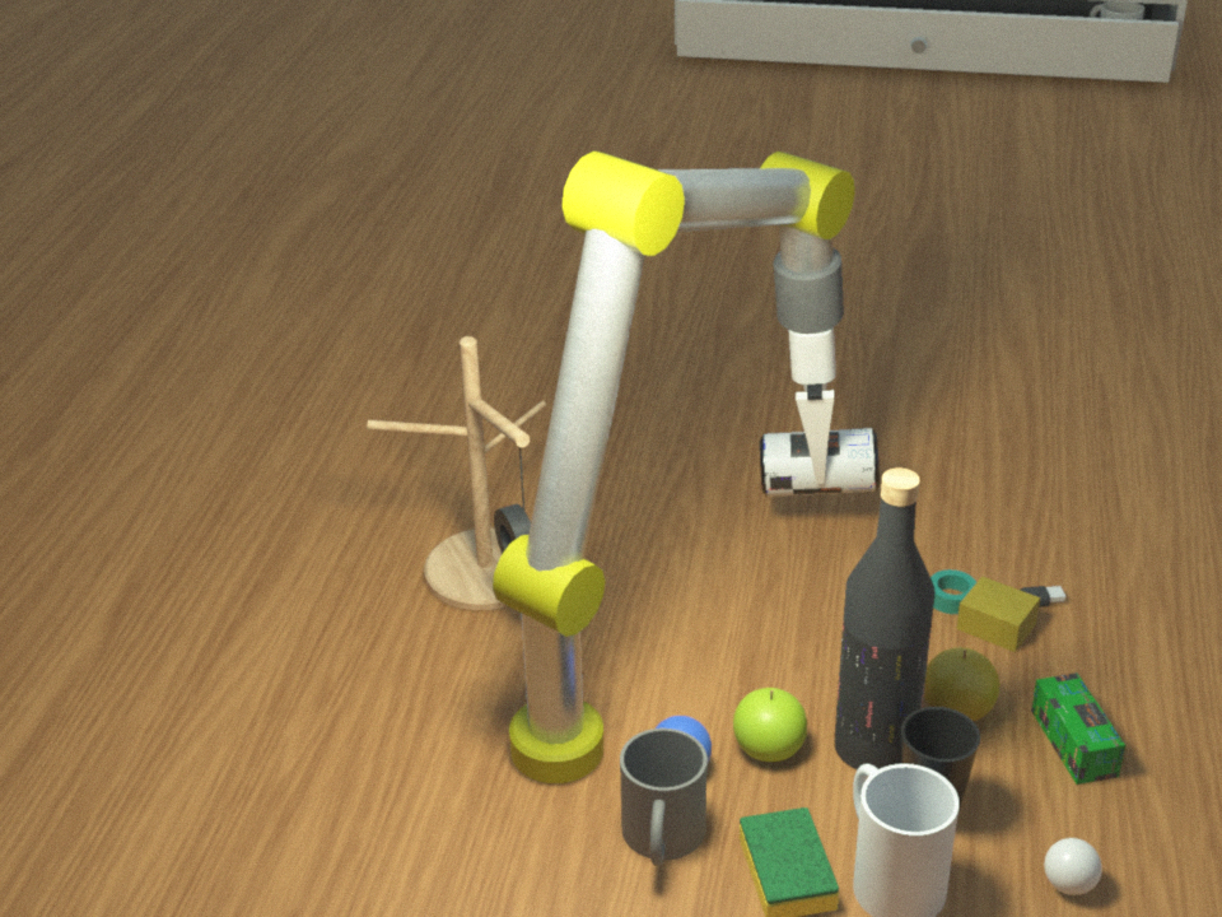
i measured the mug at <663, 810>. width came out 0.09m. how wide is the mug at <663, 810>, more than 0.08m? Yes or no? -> yes
